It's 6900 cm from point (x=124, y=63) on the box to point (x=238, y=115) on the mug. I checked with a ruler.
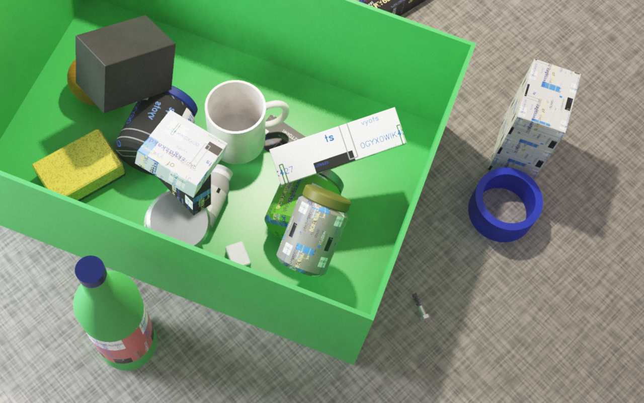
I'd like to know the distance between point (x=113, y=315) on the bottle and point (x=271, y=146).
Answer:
Approximately 41.9 cm.
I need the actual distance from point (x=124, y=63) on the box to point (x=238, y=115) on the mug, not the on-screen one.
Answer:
About 23 cm, going by the photo. Is 6900 cm a typo?
